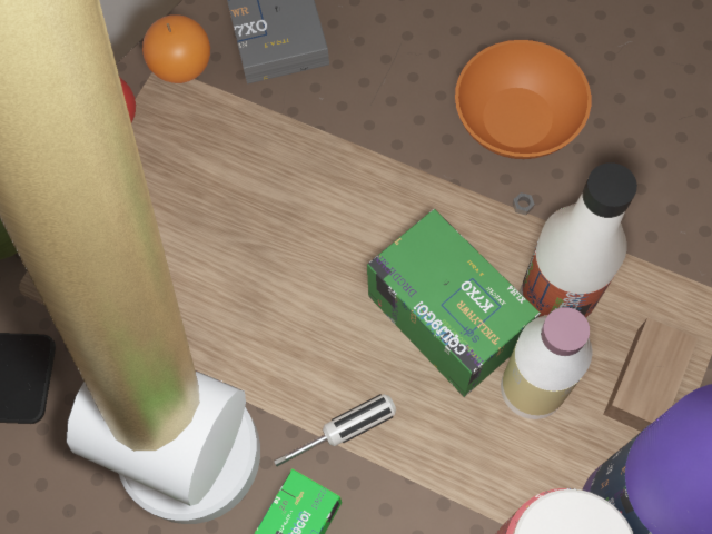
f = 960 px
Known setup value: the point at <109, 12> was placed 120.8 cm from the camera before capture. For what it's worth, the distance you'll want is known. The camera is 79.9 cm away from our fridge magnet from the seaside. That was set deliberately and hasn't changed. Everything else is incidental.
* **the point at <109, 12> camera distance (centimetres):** 120.8
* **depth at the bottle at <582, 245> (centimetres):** 64.8
